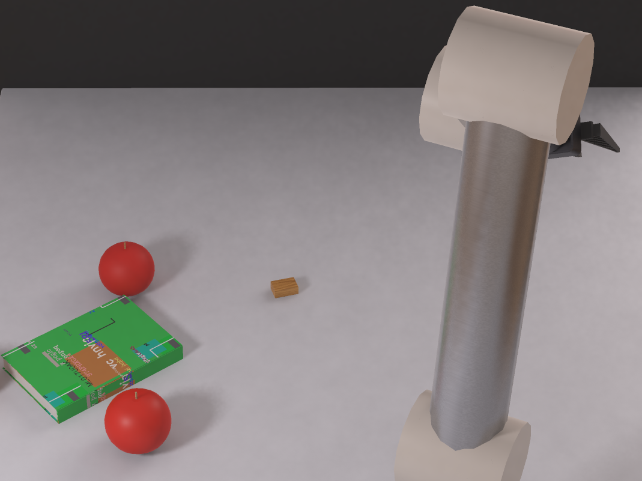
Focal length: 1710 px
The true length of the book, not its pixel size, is 0.2 metres.
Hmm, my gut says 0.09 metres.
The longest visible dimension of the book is 0.2 metres.
